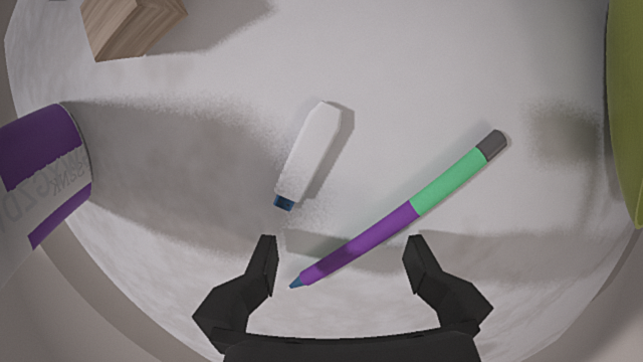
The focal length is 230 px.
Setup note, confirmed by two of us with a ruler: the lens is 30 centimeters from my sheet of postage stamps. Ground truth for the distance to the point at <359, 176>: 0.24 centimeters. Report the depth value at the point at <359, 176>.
0.24 centimeters can't be right. It looks like about 9.4 centimeters.
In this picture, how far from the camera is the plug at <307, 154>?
around 8.5 centimeters
